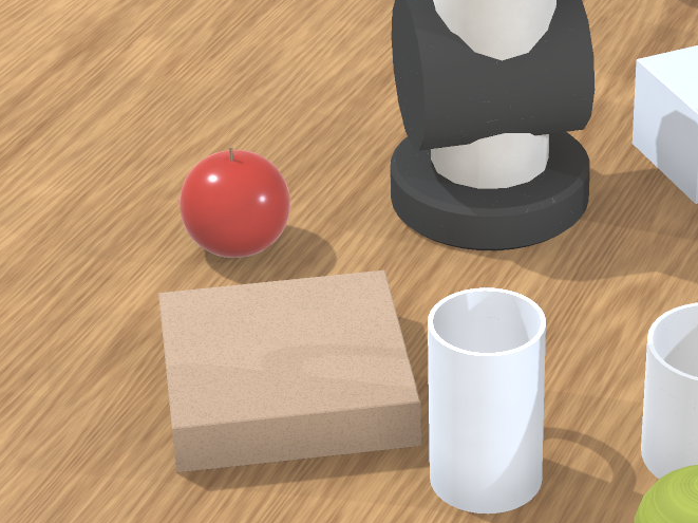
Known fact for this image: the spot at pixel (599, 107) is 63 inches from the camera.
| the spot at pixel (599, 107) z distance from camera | 63 inches. |
